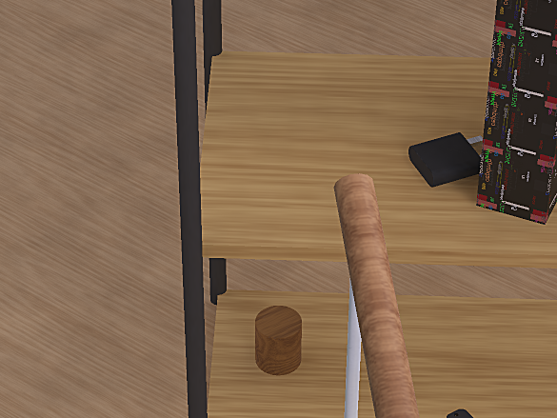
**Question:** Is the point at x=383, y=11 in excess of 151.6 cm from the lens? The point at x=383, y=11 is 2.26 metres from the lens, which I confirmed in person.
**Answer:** yes

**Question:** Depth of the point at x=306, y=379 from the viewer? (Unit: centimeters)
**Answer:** roughly 179.1 cm

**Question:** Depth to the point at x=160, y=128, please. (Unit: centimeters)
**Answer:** roughly 209.5 cm

